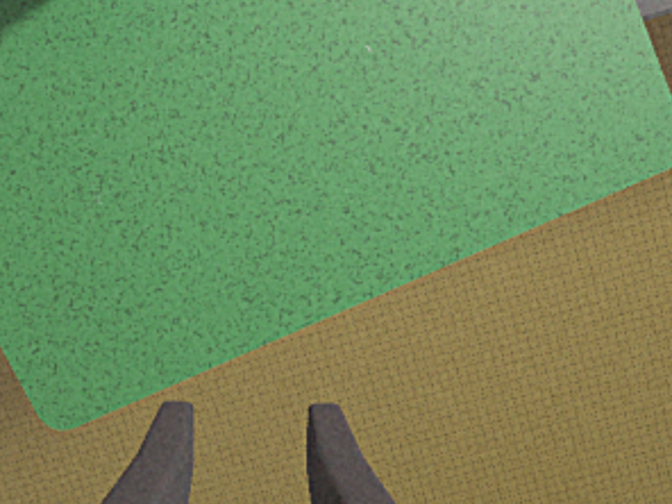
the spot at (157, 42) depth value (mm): 279
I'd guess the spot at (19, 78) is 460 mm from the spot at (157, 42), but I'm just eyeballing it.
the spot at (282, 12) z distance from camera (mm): 281
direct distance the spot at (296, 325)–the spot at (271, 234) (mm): 38
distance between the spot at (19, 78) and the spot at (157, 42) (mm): 55
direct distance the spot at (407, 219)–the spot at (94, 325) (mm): 131
